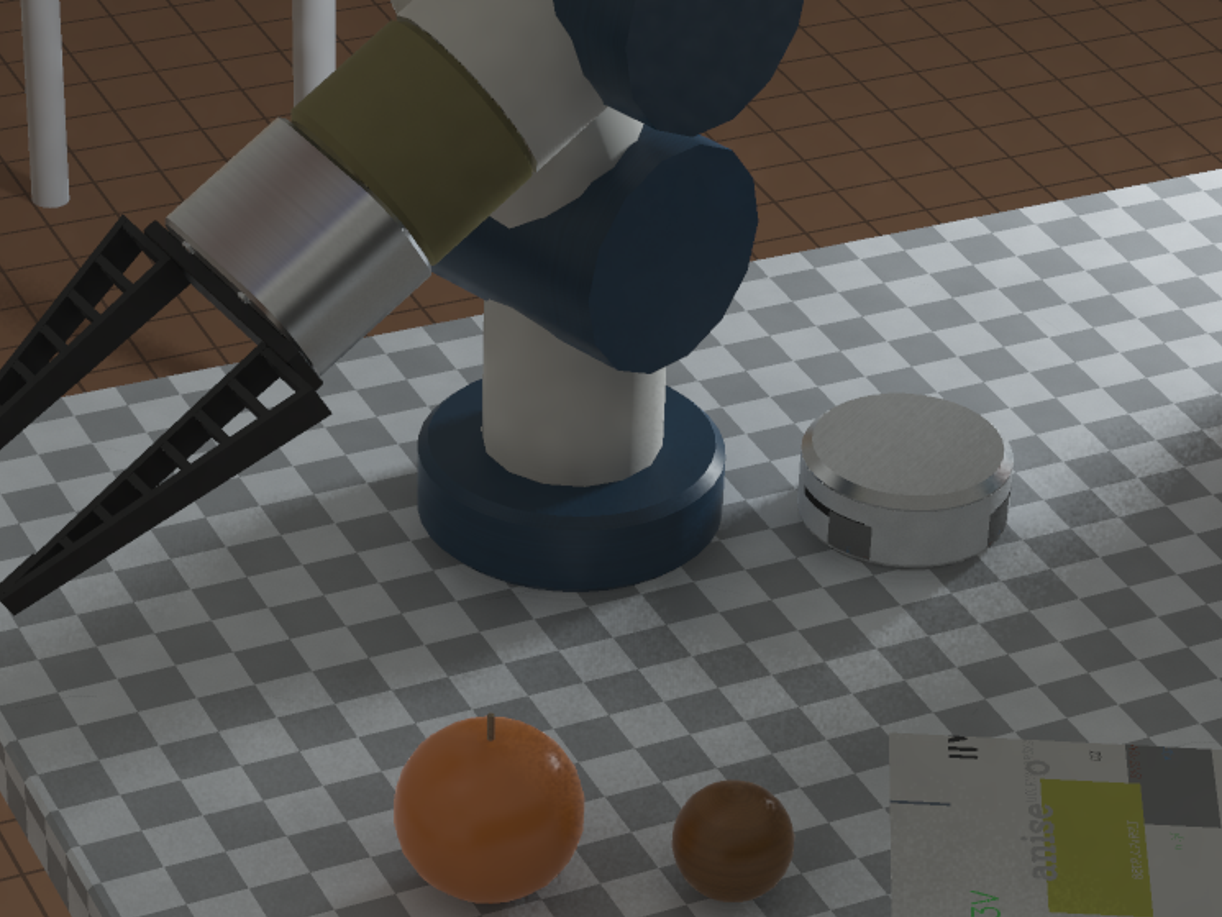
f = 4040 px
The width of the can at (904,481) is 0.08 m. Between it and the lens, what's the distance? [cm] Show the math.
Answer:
True size = 8.0 cm, as given
Edges: (799, 473), (1010, 489)
Size in pixels = sqrt((1010 - 799)^2 + (489 - 473)^2) = 212 px
Depth = focal length * true size / size in pixels = 4040 * 8.0 / 212 = 152.5 cm
